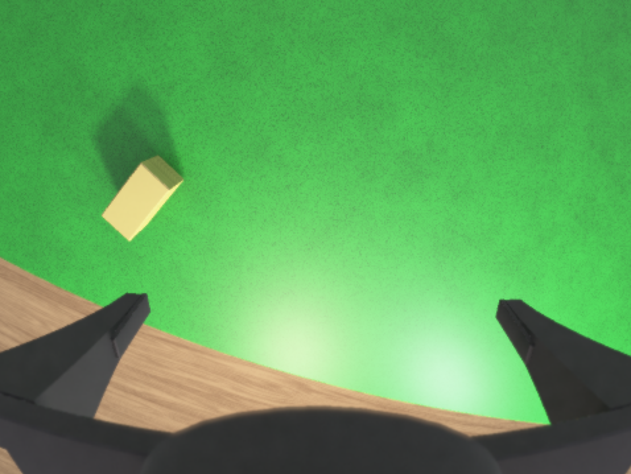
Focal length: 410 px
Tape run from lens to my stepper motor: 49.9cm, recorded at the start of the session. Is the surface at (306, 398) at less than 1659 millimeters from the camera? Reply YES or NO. YES
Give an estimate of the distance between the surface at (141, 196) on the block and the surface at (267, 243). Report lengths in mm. 150 millimeters
